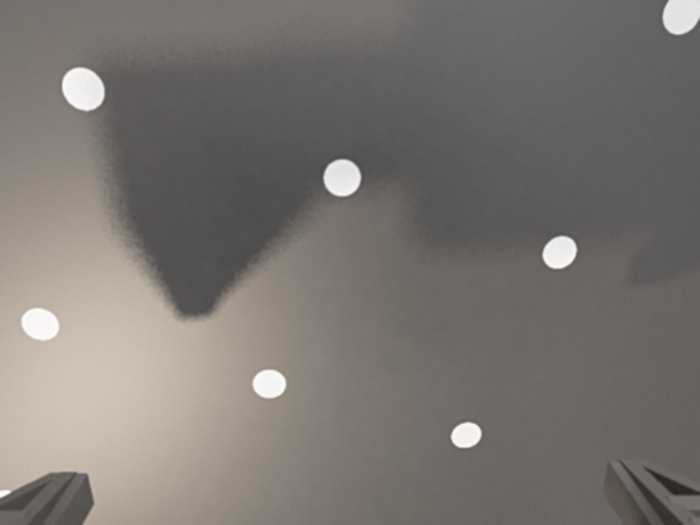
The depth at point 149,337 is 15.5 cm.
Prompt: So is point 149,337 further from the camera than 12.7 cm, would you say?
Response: yes

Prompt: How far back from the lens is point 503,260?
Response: 15.5 cm

